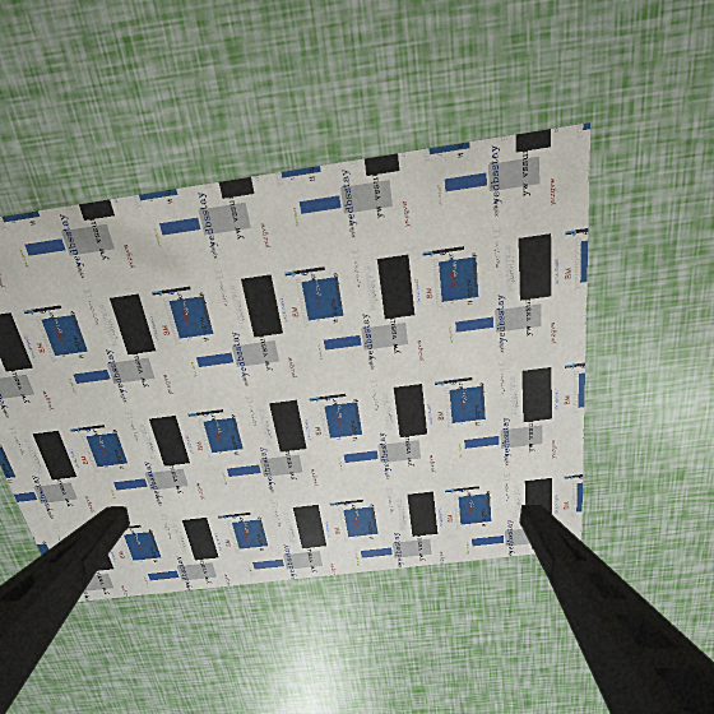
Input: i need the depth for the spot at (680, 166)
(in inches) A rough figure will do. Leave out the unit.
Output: 7
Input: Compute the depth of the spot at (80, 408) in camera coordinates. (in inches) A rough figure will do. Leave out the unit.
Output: 8
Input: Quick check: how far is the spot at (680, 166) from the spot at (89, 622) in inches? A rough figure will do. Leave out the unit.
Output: 15
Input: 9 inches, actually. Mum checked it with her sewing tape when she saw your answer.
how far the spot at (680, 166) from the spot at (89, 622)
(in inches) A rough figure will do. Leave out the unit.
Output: 9
